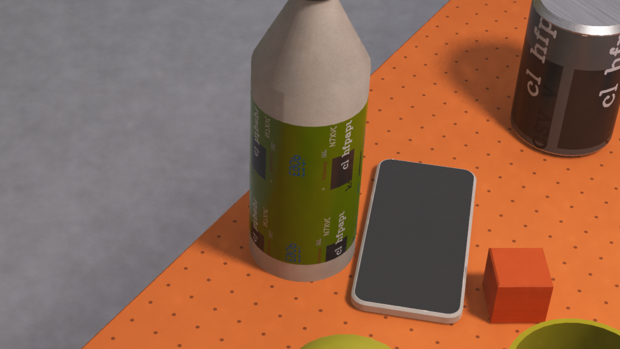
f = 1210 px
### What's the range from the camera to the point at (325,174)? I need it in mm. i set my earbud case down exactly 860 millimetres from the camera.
Roughly 701 millimetres

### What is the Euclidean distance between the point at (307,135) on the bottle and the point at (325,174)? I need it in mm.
Roughly 32 millimetres

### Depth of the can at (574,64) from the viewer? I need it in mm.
Roughly 807 millimetres

